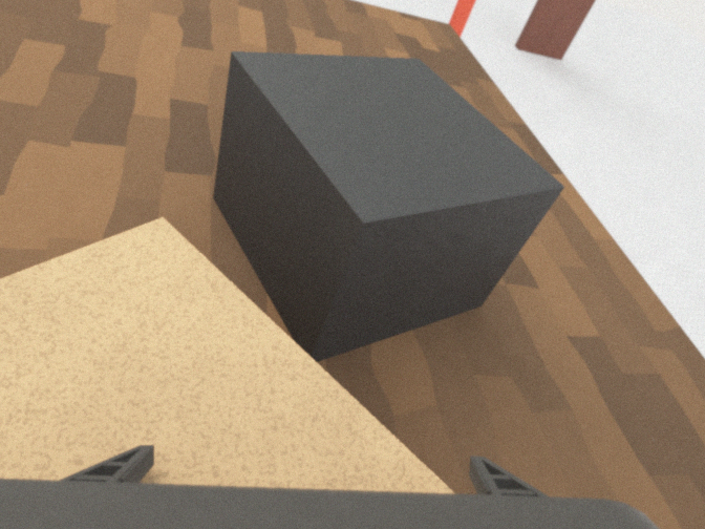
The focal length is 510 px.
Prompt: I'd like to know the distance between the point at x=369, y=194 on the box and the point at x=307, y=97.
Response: 7.4 cm

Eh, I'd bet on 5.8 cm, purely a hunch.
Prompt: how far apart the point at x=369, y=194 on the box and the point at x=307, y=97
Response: 7.4 cm

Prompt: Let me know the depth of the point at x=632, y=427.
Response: 28.8 cm

